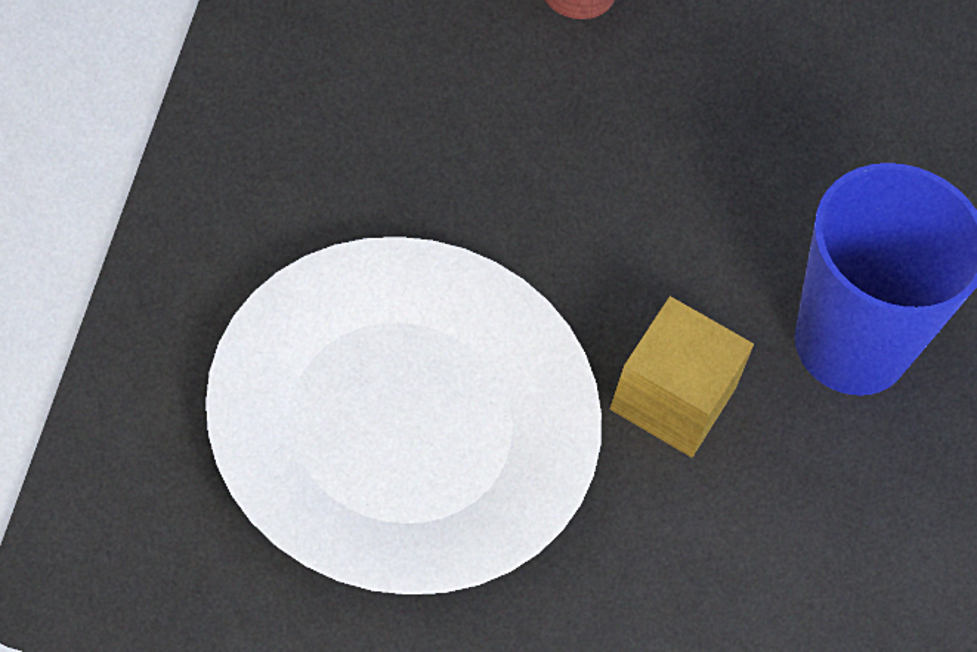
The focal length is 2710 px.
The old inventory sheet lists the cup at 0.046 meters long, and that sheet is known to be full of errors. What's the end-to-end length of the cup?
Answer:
Around 0.105 meters long.
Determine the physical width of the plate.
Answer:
It measures about 0.172 meters.
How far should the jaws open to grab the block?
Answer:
It's about 0.044 meters across.
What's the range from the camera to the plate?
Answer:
1.194 meters or so.
